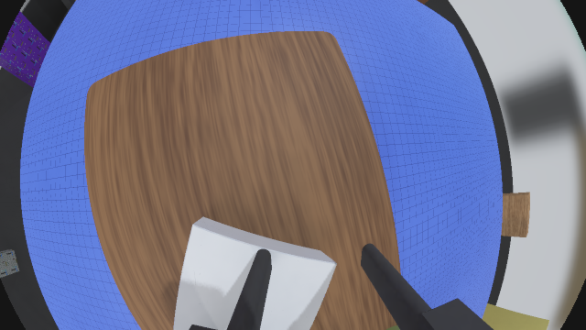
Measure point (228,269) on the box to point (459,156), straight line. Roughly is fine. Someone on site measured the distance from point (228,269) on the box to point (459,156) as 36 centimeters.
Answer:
36 centimeters
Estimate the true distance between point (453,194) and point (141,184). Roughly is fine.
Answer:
40 centimeters
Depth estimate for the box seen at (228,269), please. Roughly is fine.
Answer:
12 centimeters
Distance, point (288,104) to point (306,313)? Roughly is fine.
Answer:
18 centimeters
